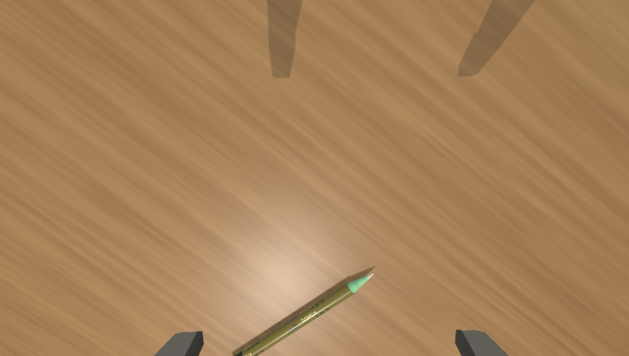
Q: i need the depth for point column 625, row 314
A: About 23 cm.
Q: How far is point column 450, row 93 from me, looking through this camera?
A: About 20 cm.
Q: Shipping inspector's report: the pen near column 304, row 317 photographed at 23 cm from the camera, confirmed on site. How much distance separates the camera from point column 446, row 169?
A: About 21 cm.
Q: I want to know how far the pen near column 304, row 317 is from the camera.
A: 23 cm.
